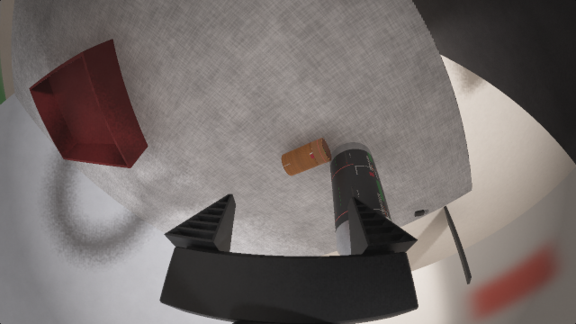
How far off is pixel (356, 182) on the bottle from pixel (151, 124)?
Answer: About 31.4cm
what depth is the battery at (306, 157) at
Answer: About 26.1cm
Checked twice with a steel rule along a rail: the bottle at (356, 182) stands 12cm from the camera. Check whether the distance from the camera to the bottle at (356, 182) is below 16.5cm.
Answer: Yes
